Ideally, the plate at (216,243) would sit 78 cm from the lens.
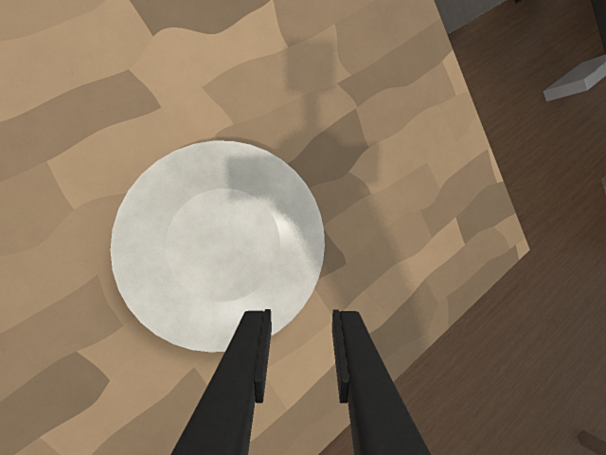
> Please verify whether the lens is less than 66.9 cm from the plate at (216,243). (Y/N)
Y
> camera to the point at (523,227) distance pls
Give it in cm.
187.4
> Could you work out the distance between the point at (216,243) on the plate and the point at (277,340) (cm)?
12.5
